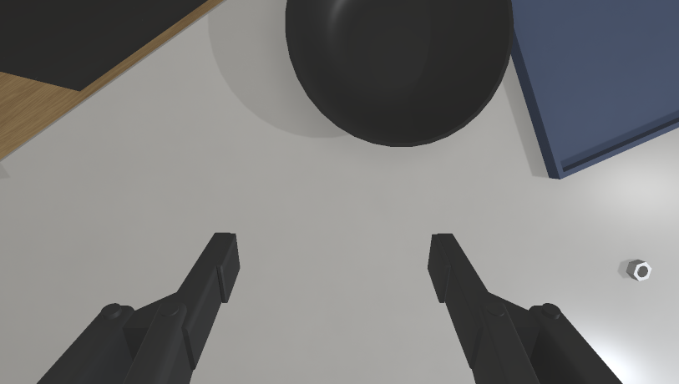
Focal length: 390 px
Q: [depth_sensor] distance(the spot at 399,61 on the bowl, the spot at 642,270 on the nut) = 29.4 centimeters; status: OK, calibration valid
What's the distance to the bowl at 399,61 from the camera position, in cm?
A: 30.3 centimeters
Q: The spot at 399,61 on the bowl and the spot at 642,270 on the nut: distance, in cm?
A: 29.4 centimeters
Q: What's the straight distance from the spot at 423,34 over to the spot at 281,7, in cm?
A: 11.1 centimeters
